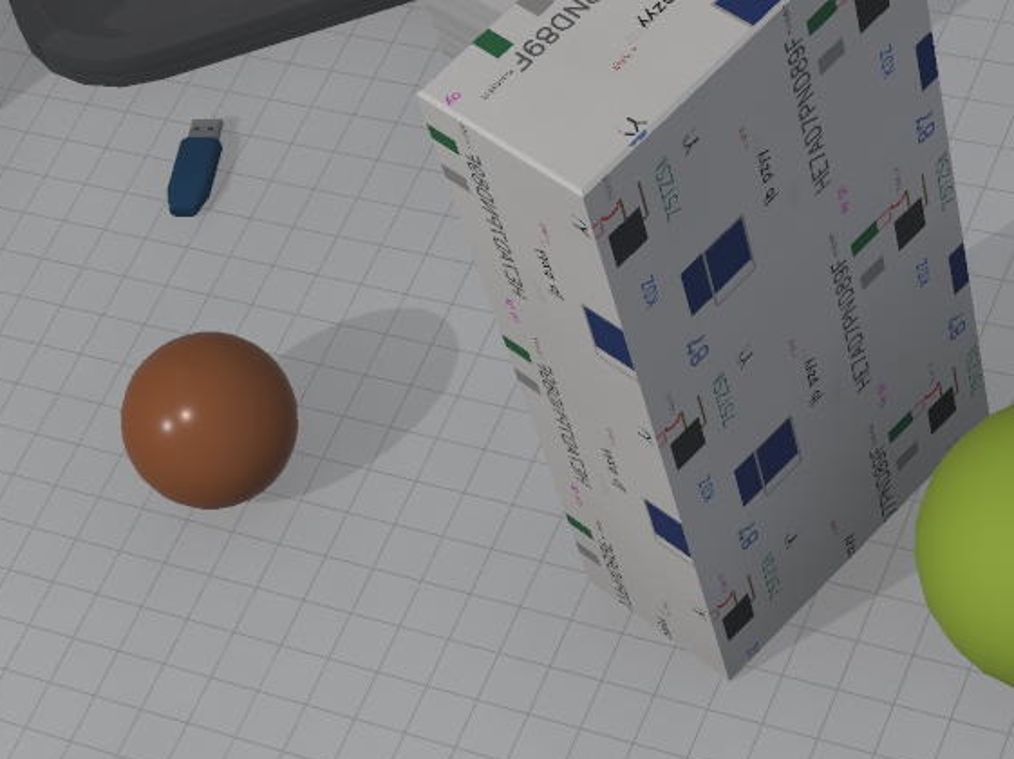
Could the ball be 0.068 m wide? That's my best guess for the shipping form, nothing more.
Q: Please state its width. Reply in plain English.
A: Probably around 0.039 m.
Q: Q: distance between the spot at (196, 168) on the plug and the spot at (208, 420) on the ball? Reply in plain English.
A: Just about 0.105 m.
